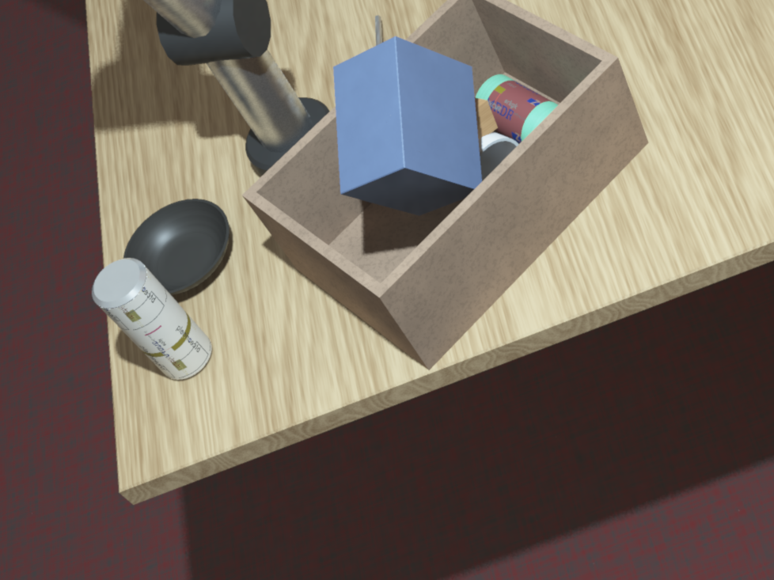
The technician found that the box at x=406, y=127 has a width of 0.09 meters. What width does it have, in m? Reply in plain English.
Width-wise, the box at x=406, y=127 comes in at 0.09 meters.
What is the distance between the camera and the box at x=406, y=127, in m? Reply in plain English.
The camera depth at the box at x=406, y=127 is 0.9 meters.
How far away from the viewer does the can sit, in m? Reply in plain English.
The distance between the lens and the can is 0.95 meters.
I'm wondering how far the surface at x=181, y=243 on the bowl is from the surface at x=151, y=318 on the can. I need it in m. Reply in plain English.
Going straight from the surface at x=151, y=318 on the can to the surface at x=181, y=243 on the bowl covers 0.14 meters.
